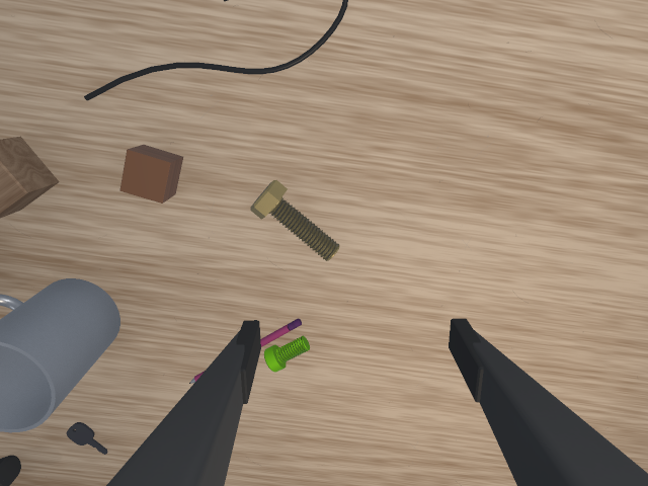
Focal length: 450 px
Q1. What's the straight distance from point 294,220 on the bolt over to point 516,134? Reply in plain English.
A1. Looks like 20.5 centimeters.

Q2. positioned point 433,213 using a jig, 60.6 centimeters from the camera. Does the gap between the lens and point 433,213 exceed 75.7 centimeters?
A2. No

